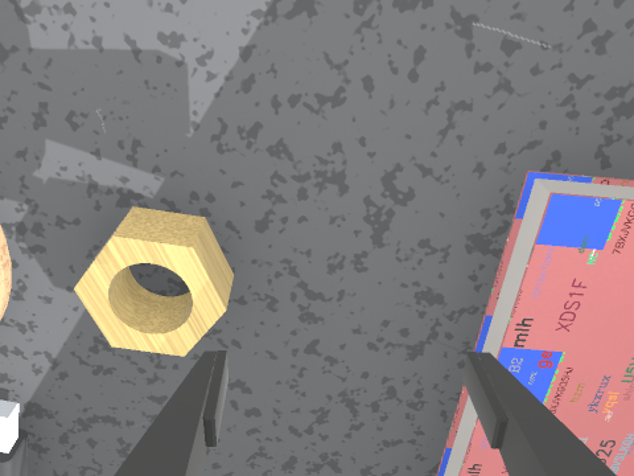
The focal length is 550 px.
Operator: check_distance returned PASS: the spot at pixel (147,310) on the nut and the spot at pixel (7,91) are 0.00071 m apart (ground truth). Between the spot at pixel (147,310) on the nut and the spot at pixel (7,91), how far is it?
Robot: It looks closer to 0.063 m, so I'd double-check that 0.00071 m.
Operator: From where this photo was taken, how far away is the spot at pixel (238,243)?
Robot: 0.144 m
